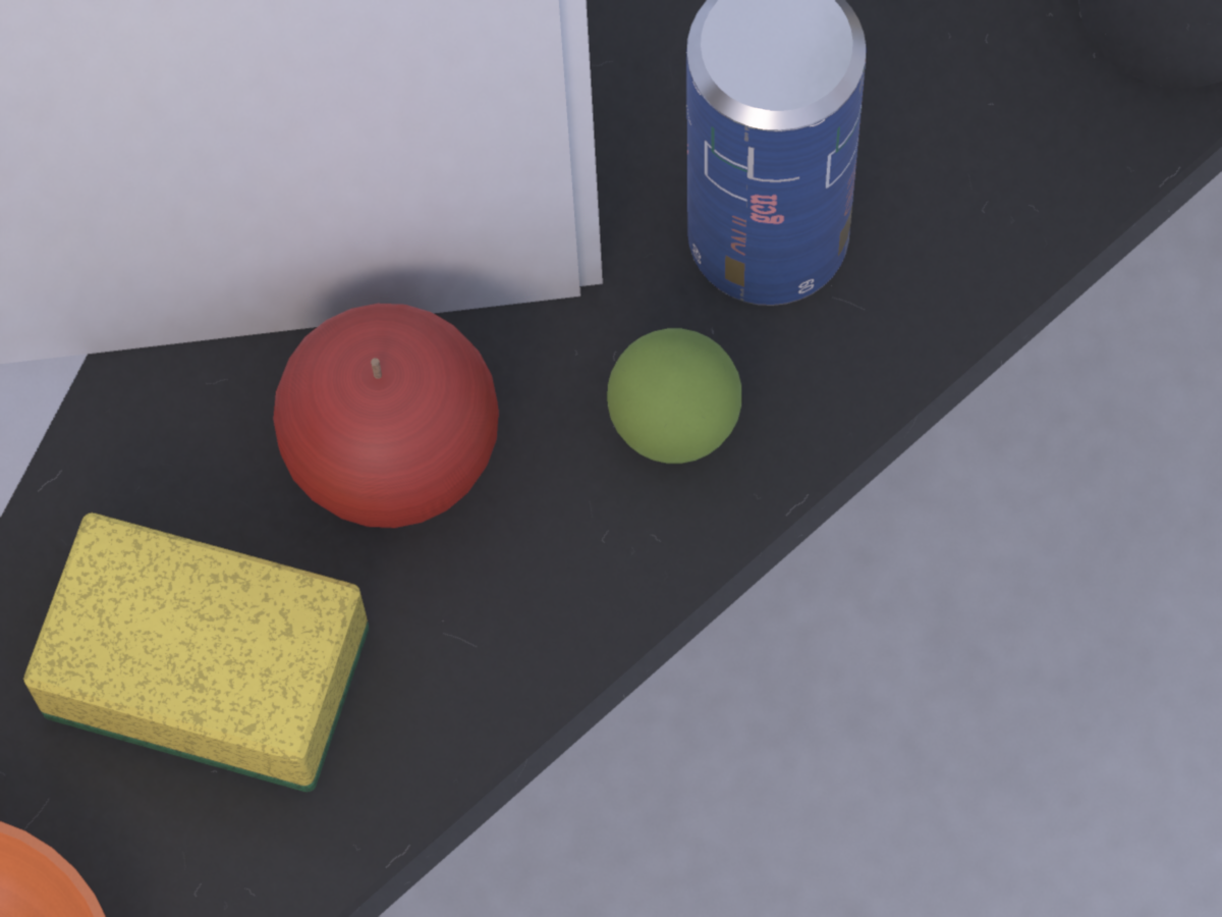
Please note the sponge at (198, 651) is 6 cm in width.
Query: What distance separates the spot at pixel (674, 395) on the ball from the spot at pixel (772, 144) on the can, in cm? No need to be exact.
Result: 9
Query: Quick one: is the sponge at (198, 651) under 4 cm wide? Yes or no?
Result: No.
